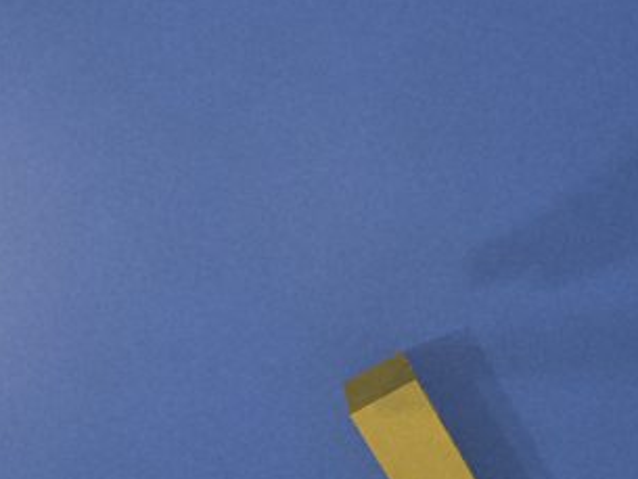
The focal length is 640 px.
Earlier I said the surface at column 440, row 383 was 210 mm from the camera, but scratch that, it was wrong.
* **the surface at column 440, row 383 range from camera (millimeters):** 290
